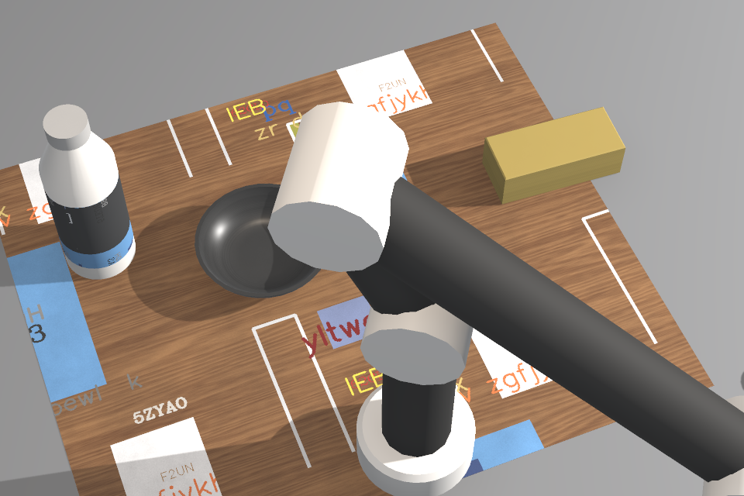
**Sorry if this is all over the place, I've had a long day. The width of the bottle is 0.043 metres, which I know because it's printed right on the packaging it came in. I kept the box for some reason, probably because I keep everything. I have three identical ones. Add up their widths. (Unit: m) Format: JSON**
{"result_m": 0.129}

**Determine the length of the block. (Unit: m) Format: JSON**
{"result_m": 0.089}

